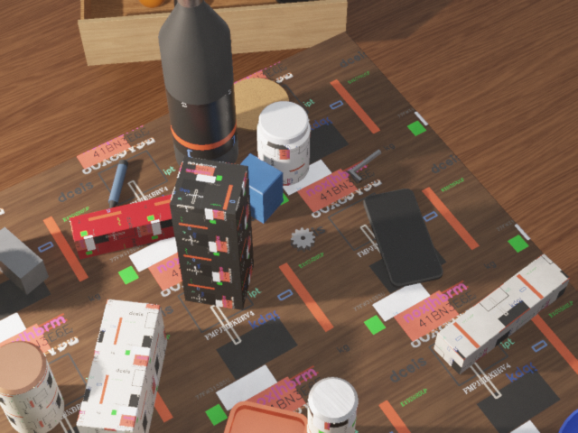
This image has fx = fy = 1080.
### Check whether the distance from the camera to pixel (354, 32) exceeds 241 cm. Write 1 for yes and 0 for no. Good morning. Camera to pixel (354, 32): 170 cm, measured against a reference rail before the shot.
0

